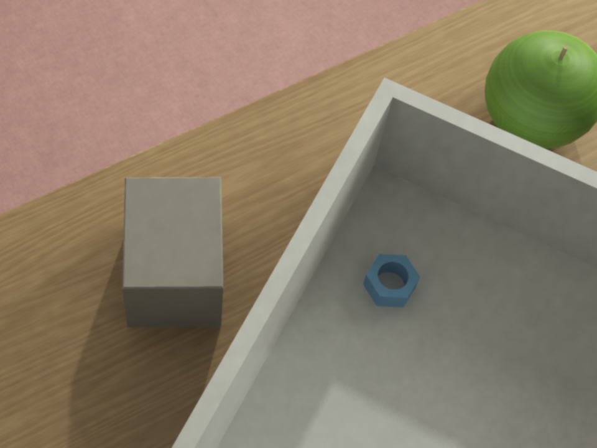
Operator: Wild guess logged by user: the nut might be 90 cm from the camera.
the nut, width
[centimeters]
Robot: Approximately 2.6 cm.
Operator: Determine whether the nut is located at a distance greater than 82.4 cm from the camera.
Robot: No.
